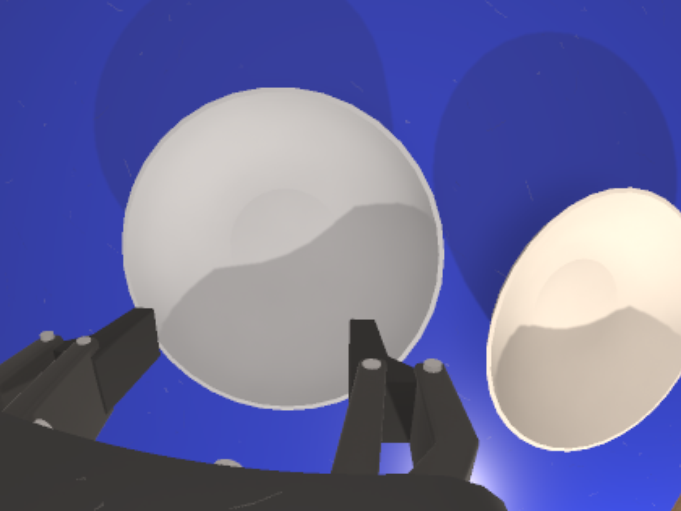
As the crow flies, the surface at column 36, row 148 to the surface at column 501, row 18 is 38.2 cm.
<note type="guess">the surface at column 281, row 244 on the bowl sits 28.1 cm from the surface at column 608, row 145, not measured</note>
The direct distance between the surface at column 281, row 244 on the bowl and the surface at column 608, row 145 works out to 25.7 cm.
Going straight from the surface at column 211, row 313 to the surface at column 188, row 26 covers 20.7 cm.
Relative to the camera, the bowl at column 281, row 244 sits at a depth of 26.6 cm.
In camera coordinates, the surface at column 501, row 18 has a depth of 23.4 cm.
